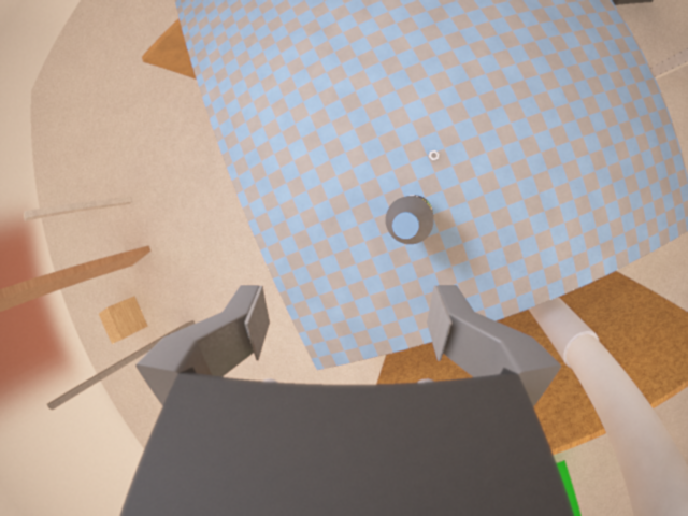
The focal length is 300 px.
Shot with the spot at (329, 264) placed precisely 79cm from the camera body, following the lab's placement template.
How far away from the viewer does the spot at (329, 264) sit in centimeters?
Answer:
79
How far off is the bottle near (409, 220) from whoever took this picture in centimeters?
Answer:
44
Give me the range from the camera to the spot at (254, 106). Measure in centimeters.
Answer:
75
